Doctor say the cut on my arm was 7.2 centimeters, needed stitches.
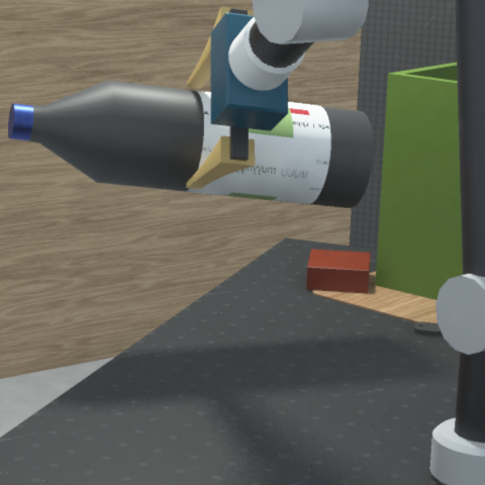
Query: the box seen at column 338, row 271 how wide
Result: 6 centimeters
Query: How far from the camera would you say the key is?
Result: 146 centimeters
